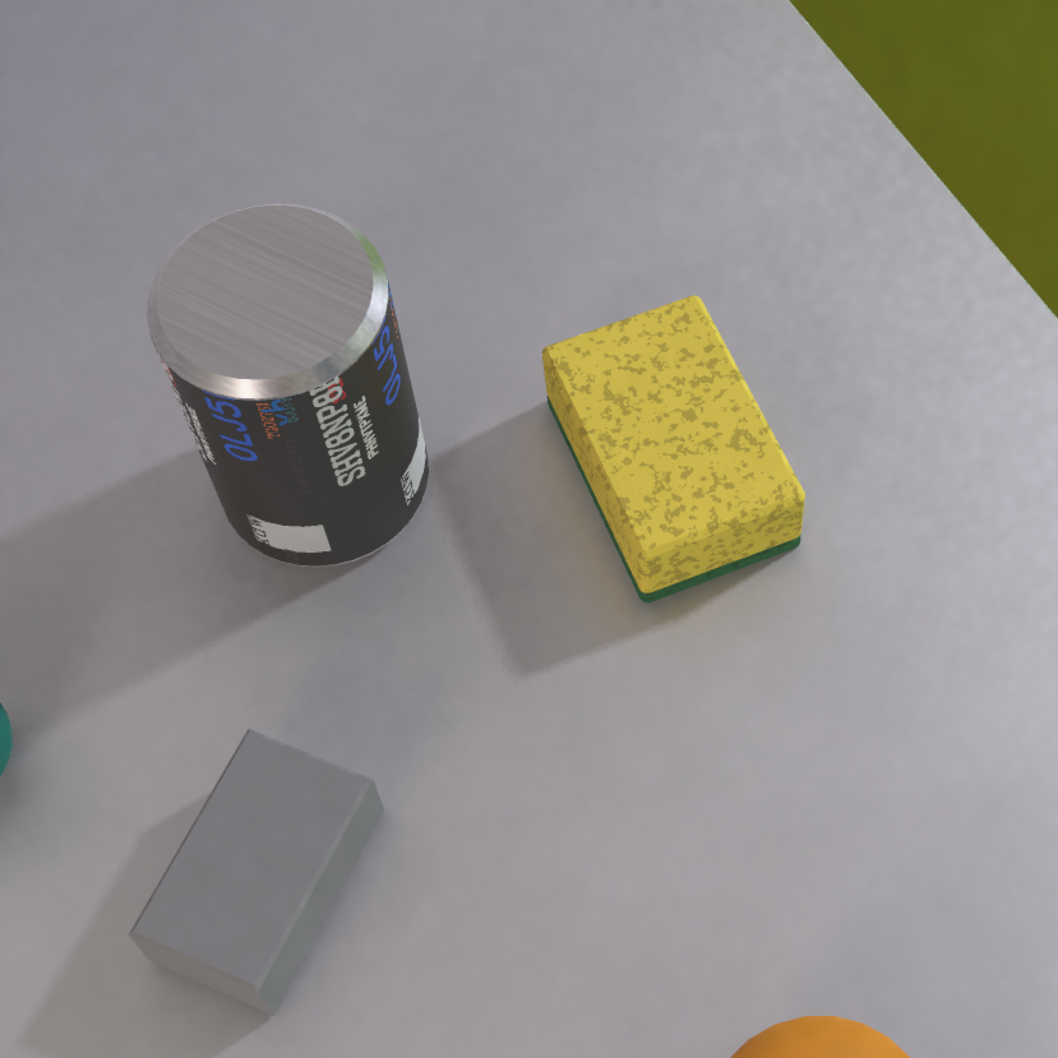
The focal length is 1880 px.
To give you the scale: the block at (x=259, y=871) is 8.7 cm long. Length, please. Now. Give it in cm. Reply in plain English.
The longest visible dimension of the block at (x=259, y=871) is 8.7 cm.
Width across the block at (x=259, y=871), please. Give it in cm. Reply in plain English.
The block at (x=259, y=871) measures 5.6 cm across.
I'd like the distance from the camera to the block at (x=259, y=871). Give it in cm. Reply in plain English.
Seen from the camera, the block at (x=259, y=871) lies at a depth of 65 cm.
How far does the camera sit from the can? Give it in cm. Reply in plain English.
Seen from the camera, the can lies at a depth of 63.3 cm.
